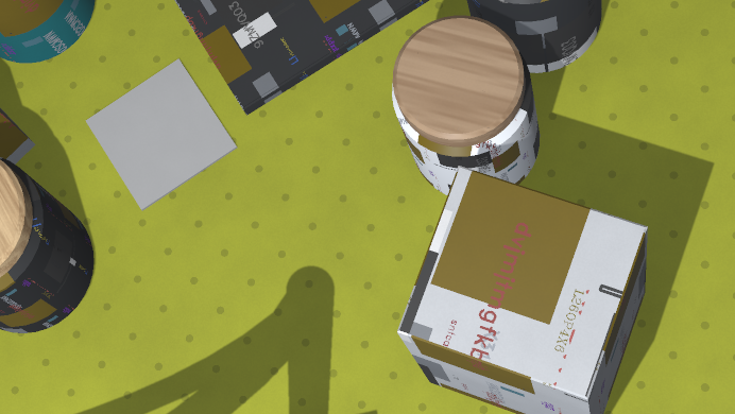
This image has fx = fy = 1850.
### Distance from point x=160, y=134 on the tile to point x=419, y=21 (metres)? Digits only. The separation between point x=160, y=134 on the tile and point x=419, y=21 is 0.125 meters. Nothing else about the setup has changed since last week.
0.125

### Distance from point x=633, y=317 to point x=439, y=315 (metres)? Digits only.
0.121

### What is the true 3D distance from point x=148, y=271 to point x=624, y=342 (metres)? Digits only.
0.208

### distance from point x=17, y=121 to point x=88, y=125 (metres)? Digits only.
0.035

